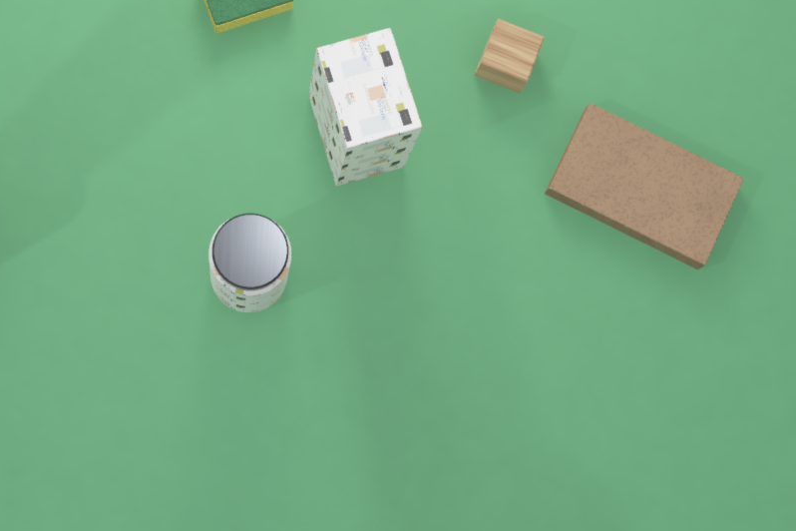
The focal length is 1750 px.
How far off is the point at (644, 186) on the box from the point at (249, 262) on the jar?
0.43 m
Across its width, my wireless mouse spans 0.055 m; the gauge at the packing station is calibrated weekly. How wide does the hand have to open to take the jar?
0.07 m
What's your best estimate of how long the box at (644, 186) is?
0.17 m
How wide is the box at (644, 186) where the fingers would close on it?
0.1 m
